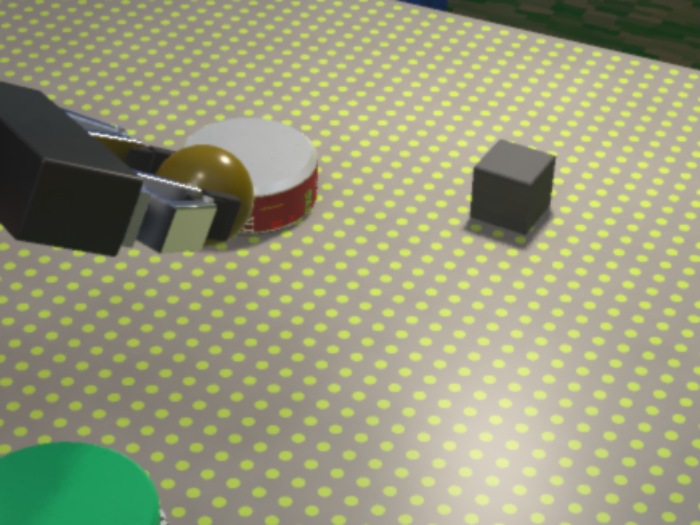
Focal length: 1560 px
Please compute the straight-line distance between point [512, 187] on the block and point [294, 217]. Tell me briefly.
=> 13.1 cm or so.
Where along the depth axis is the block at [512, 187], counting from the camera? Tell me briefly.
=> Approximately 92.2 cm.
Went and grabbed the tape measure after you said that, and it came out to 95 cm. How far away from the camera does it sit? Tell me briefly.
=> Using the given value, 95 cm.
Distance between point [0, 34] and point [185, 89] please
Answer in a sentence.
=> It comes to 16.1 cm.
